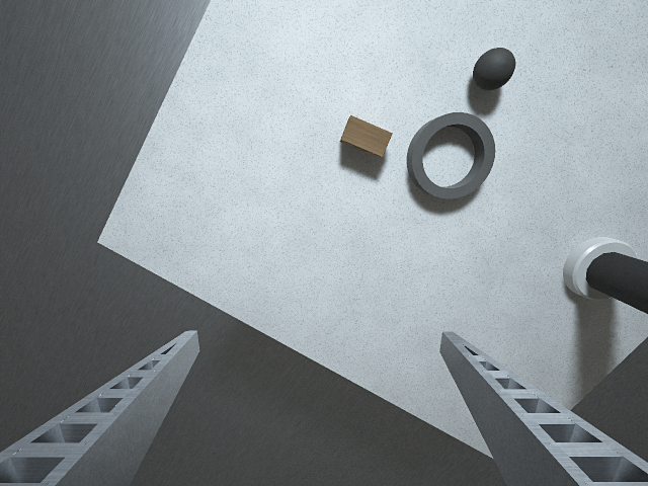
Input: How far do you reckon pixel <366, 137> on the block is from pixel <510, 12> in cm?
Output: 22.2 cm
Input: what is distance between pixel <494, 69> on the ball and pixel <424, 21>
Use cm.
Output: 10 cm
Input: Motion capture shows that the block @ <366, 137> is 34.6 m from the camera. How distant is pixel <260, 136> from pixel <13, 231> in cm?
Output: 148.8 cm
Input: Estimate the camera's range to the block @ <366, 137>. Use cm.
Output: It looks closer to 34.6 cm, so I'd double-check that 34.6 m.
